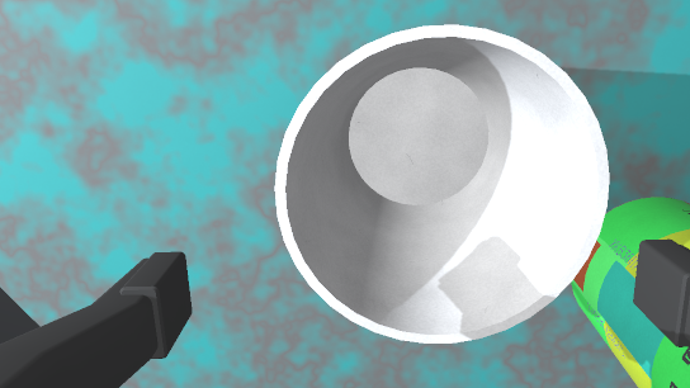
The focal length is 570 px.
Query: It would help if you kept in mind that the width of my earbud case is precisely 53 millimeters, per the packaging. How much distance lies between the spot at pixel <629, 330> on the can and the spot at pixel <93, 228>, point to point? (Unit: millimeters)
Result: 224
